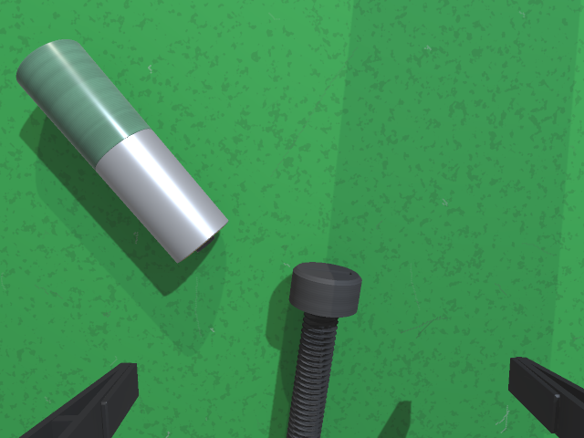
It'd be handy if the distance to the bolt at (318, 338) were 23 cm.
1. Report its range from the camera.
Approx. 12.6 cm.
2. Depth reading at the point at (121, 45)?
Approx. 12.7 cm.
